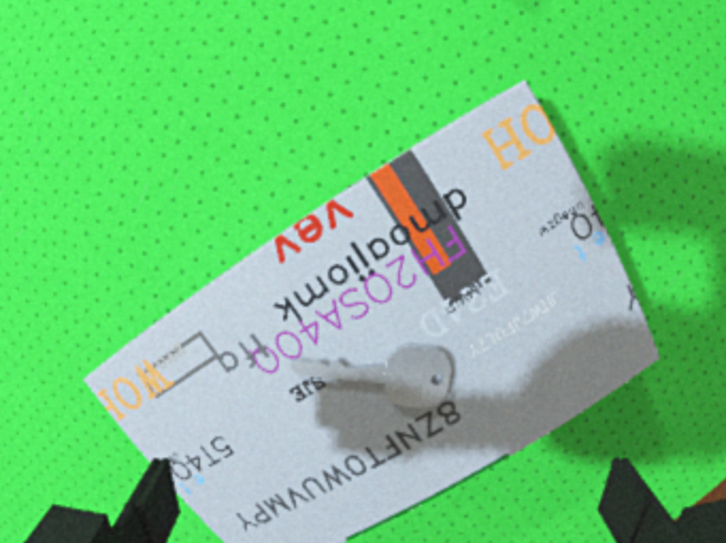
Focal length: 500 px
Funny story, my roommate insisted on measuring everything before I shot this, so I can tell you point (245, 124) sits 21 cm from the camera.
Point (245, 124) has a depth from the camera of 21 cm.
